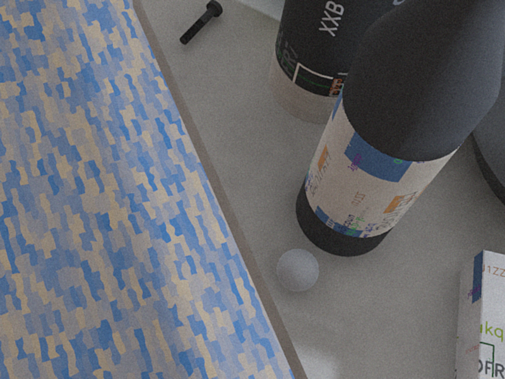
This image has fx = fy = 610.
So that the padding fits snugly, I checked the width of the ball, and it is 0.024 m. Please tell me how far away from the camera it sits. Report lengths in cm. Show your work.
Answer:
True size = 2.4 cm (as stated)
Edges: (276, 270), (318, 270)
Apparent size = 318 - 276 = 42 px
Depth = focal length * true size / apparent size = 610 * 2.4 / 42 = 34.9 cm
